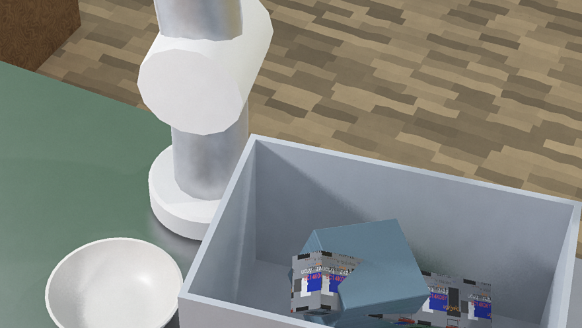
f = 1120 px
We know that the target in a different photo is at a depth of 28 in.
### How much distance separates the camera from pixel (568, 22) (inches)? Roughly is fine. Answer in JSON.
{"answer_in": 111}

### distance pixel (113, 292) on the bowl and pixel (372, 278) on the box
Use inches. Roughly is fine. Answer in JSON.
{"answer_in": 12}

